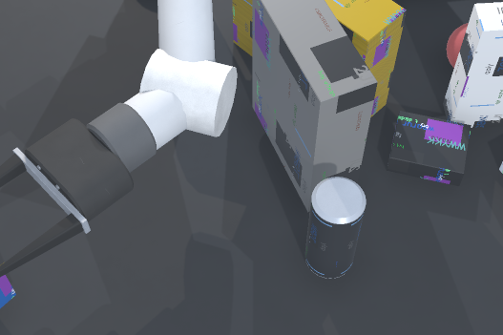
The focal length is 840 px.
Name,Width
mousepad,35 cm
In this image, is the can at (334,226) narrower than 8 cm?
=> yes
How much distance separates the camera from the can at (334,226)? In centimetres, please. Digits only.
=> 81.7
